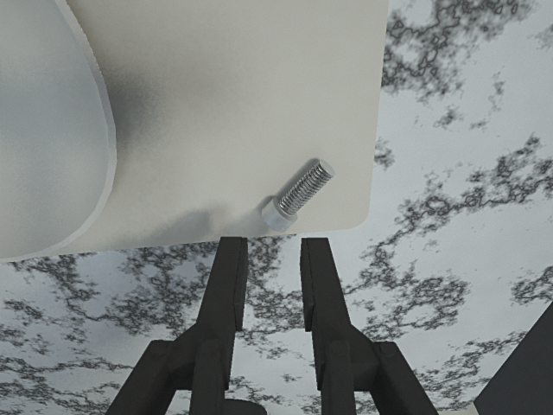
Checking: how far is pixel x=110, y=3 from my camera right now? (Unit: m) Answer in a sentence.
The distance between the lens and pixel x=110, y=3 is 0.131 meters.
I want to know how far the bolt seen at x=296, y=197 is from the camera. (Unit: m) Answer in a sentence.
The range from the camera to the bolt seen at x=296, y=197 is 0.175 meters.
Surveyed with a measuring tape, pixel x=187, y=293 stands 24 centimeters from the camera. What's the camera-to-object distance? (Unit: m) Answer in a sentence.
The camera sees pixel x=187, y=293 at a depth of 0.24 meters.
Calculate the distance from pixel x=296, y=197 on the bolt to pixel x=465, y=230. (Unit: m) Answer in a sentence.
Measured in 3D, the distance from pixel x=296, y=197 on the bolt to pixel x=465, y=230 is 0.119 meters.
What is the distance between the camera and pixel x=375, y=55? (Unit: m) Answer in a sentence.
Measured from the camera, pixel x=375, y=55 is 0.143 meters away.
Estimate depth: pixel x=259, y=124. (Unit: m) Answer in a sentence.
Measured from the camera, pixel x=259, y=124 is 0.161 meters away.
